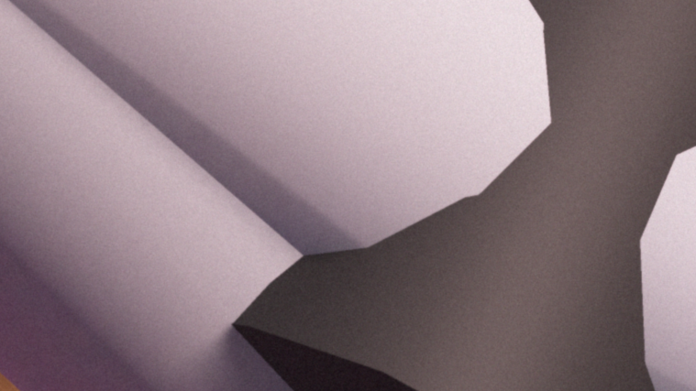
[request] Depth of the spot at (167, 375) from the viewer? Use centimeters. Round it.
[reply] 30cm.
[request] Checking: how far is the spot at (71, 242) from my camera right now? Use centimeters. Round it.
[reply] 28cm.
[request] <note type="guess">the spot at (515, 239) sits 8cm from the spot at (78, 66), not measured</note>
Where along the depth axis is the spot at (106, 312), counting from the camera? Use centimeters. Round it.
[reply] 29cm.
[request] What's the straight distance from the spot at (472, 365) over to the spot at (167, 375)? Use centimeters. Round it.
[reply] 5cm.
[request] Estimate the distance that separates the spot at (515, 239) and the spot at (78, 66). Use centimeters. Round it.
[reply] 7cm.
